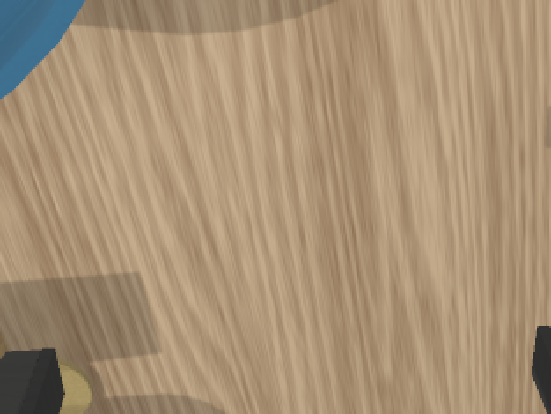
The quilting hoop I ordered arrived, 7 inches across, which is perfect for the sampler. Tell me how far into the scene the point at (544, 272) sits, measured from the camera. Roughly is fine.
7 inches
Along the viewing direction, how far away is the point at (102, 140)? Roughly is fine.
6 inches
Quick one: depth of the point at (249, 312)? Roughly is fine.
7 inches
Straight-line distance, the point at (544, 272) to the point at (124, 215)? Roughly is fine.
4 inches
